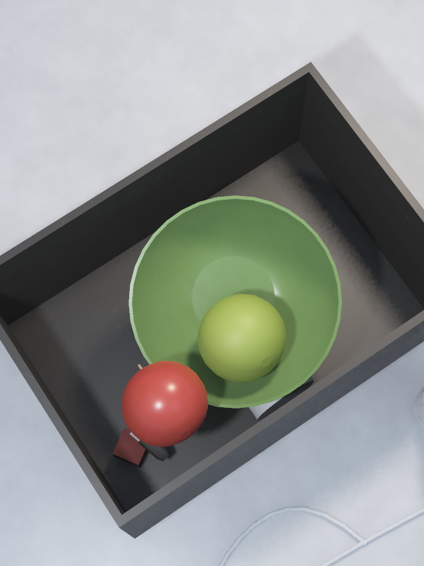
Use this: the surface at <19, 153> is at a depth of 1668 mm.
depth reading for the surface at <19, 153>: 1668 mm.
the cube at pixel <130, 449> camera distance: 1509 mm.
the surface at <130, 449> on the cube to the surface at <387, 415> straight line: 352 mm.
